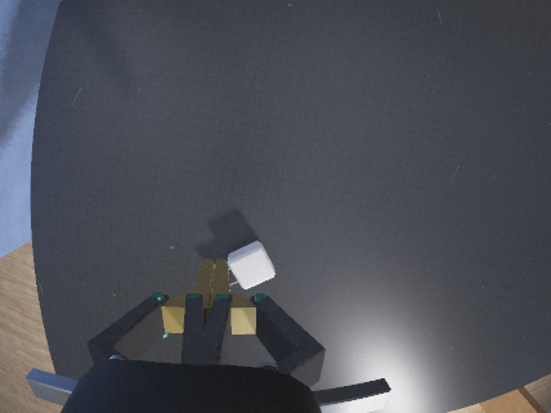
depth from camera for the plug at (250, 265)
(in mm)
204 mm
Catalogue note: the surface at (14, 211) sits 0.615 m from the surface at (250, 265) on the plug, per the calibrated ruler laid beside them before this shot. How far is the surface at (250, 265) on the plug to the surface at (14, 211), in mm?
615 mm
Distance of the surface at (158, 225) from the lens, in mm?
207 mm
